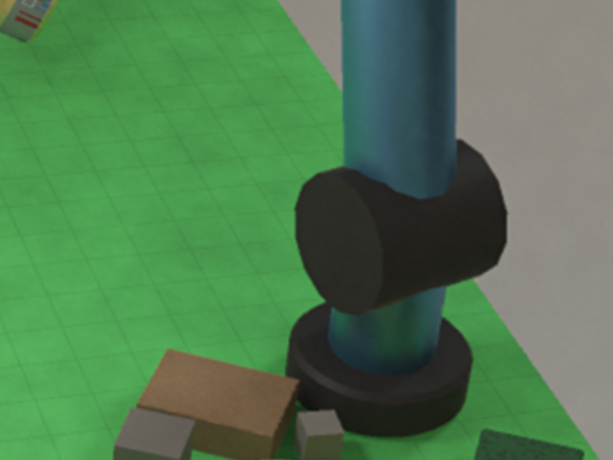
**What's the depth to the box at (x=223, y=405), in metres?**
Measured from the camera, the box at (x=223, y=405) is 1.59 m away.

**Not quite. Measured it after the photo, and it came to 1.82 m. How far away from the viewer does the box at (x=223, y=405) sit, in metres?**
The camera depth at the box at (x=223, y=405) is 1.82 m.

